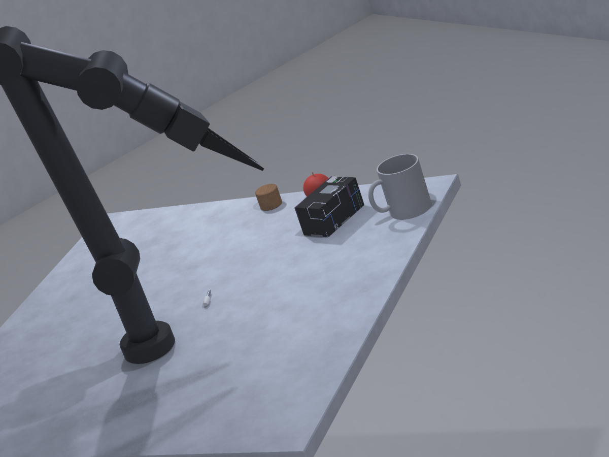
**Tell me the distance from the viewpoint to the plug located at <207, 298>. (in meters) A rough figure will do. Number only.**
3

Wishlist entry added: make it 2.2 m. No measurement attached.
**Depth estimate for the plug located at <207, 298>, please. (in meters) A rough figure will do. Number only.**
3

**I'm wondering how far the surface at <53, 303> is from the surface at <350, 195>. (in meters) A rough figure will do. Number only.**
0.7

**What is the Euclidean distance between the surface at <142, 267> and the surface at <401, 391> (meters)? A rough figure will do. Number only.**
1.2

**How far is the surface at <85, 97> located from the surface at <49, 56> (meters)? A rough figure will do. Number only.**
0.1

